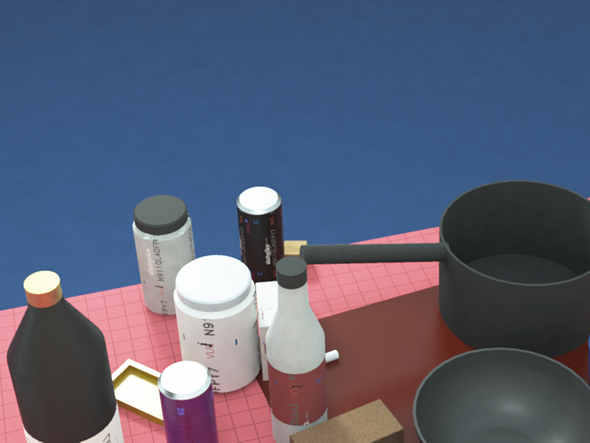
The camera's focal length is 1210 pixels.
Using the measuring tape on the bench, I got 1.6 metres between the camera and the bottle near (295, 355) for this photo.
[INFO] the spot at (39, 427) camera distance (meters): 1.457
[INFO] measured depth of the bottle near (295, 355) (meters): 1.6
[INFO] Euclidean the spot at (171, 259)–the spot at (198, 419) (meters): 0.357
